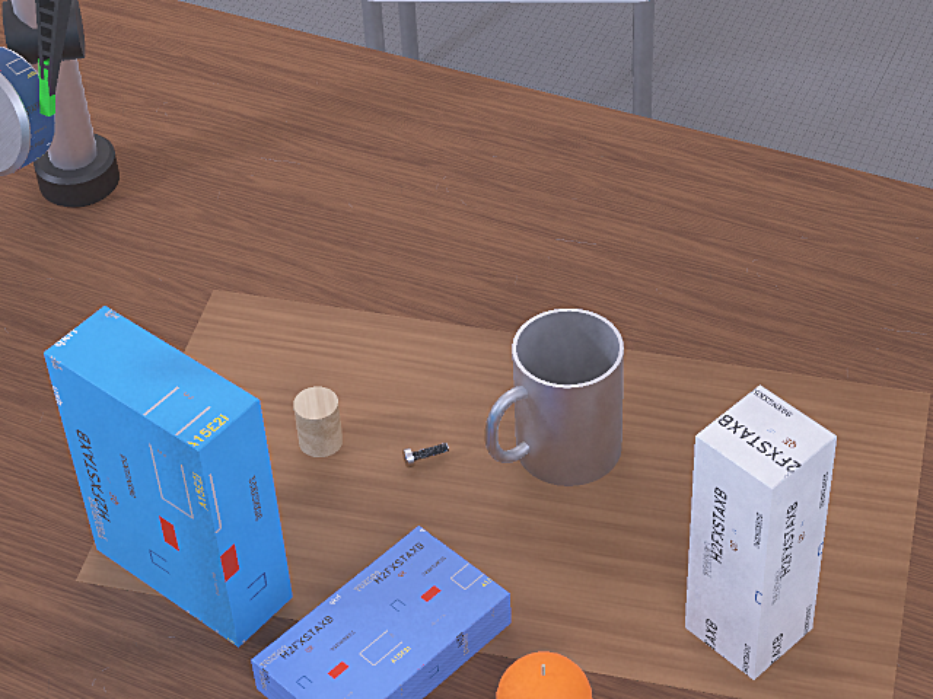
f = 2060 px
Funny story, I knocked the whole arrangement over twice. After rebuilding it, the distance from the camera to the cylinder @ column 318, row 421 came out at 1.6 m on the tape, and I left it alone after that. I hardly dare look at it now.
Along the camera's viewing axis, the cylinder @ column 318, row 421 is 1.6 m out.
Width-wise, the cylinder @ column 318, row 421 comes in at 0.03 m.
